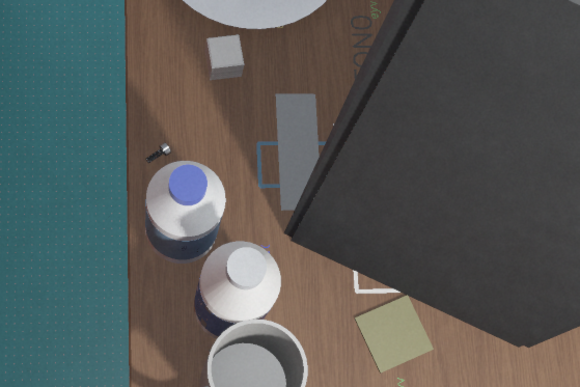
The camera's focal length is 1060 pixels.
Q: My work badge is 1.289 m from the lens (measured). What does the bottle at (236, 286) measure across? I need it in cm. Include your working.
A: Distance ≈ 83.2 cm
Edges: (218, 248), (248, 318)
Size in pixels = √((248 - 218)² + (318 - 248)²) = 76 px
Physical size = distance × size in pixels / focal length = 83.2 × 76 / 1060 = 6.0 cm
